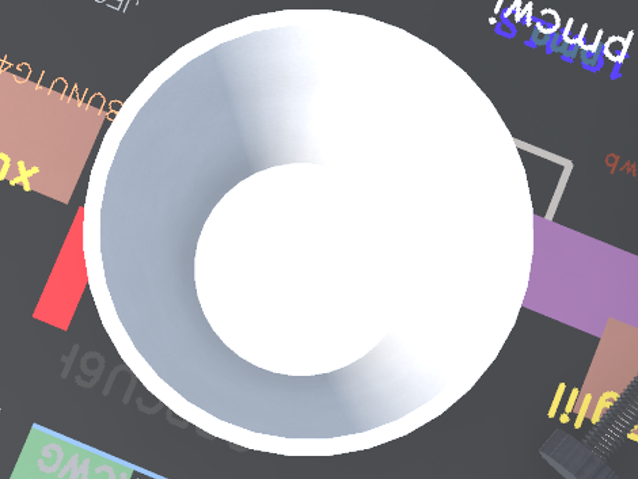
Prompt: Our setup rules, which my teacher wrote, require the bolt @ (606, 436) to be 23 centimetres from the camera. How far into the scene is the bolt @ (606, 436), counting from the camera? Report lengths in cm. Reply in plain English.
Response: In camera coordinates, the bolt @ (606, 436) has a depth of 31.2 centimetres.

